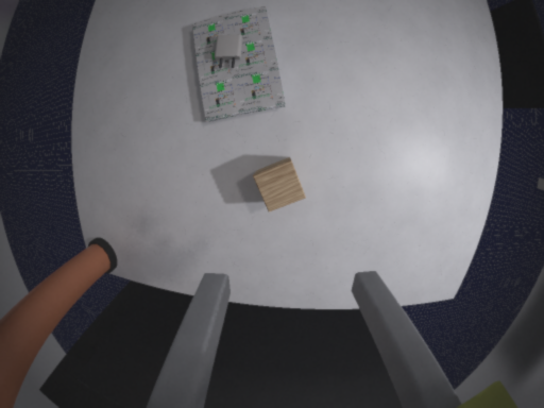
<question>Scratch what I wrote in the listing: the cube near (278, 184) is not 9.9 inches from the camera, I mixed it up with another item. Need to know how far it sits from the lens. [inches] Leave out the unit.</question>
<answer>11.5</answer>
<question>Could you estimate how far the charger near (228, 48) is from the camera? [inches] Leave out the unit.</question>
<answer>10.1</answer>
